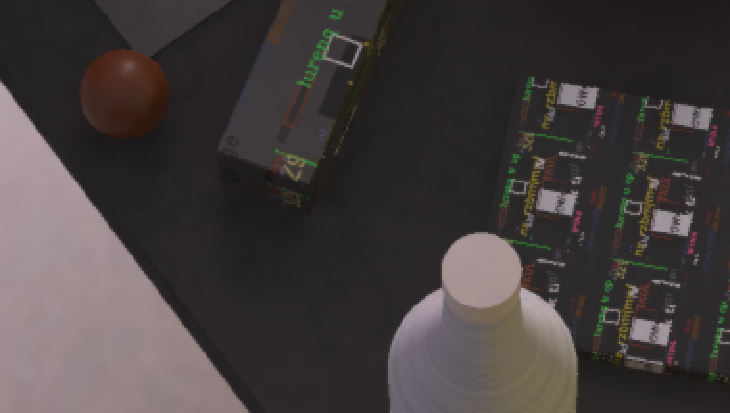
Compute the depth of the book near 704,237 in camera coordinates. 2.12 m.
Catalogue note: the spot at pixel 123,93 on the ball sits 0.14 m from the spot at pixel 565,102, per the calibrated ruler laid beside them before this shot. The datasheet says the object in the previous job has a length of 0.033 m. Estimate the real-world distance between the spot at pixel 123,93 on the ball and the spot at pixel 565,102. 0.14 m.
